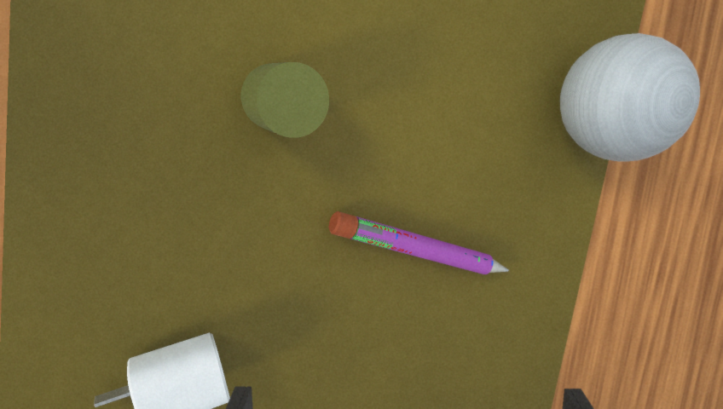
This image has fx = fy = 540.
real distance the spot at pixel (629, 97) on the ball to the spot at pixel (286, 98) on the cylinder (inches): 6.5
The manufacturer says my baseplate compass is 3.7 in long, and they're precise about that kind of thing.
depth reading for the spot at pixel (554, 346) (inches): 14
